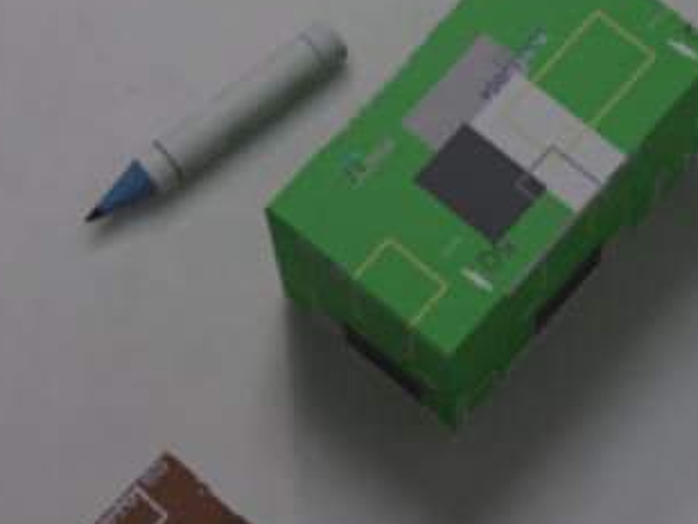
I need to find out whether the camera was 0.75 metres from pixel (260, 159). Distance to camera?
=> 0.836 metres.
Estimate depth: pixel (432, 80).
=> 0.759 metres.
